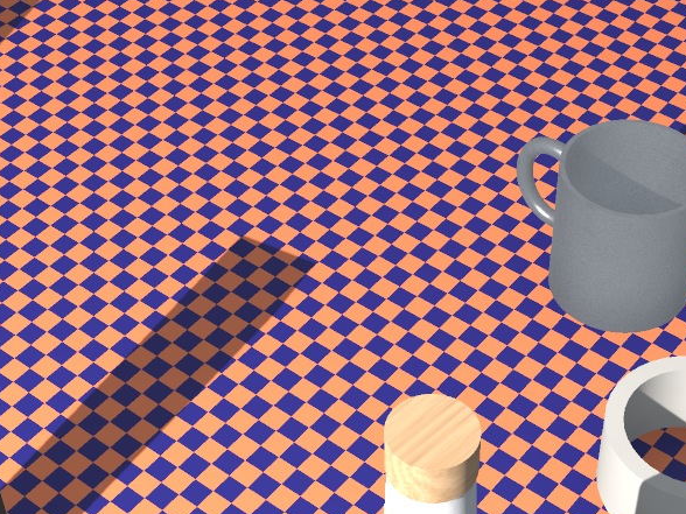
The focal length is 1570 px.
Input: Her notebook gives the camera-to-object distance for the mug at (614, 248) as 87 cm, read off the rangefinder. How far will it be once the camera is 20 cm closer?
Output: 67 cm
